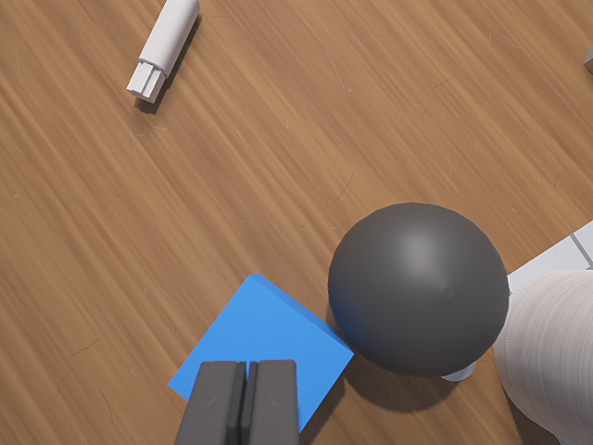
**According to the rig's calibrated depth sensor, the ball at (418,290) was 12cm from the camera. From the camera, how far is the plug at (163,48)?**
roughly 18cm

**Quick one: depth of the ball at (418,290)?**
12cm

